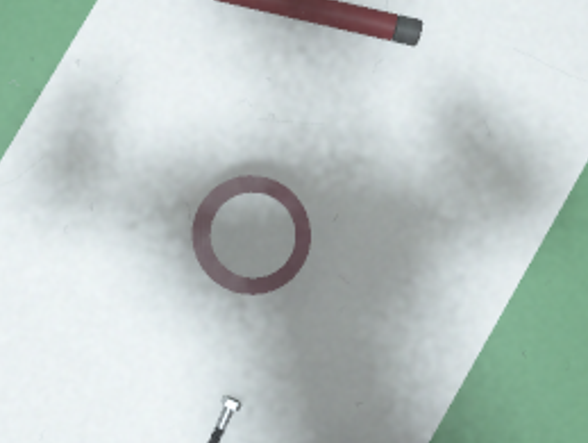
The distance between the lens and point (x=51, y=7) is 44.8 cm.
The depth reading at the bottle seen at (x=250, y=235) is 36 cm.
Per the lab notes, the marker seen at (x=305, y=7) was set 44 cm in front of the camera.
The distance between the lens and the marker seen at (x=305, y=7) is 44 cm.
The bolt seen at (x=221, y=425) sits 44.2 cm from the camera.
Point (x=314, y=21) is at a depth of 44.4 cm.
